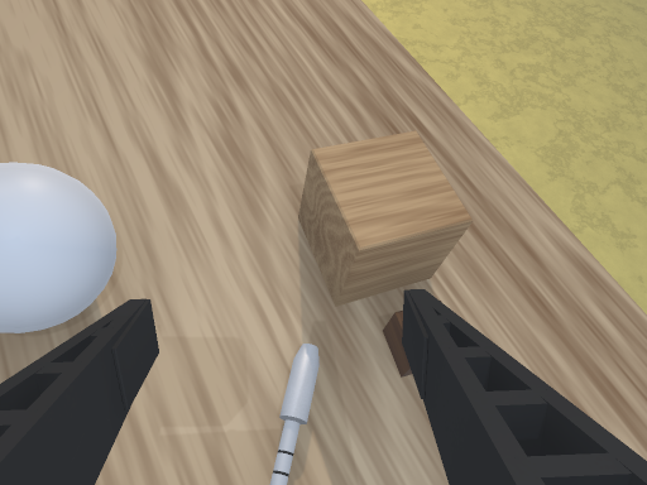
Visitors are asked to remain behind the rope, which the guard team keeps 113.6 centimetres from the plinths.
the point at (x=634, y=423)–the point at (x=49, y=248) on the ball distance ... 26.3 centimetres
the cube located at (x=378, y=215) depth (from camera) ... 19.4 centimetres
